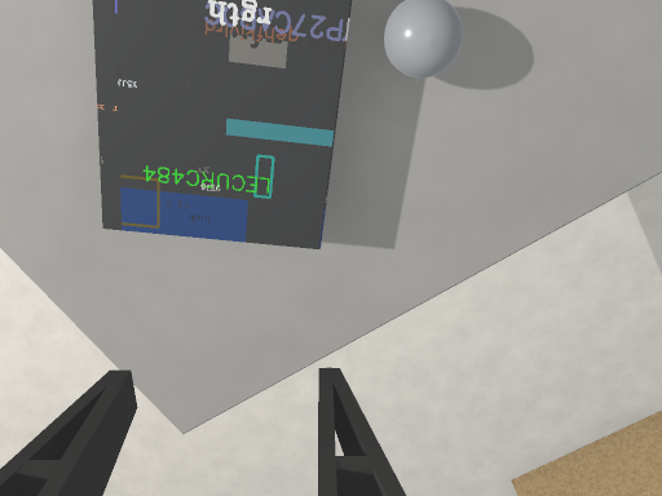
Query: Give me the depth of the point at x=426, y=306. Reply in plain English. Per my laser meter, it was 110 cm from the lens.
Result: 110 cm, as you mentioned.
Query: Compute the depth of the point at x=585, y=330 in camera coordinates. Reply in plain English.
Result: The camera is 113.6 cm from the point at x=585, y=330.
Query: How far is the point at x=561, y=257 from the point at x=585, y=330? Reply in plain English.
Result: I get 18 cm.
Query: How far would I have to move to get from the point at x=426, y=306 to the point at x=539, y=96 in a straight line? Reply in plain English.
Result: I get 84.8 cm.
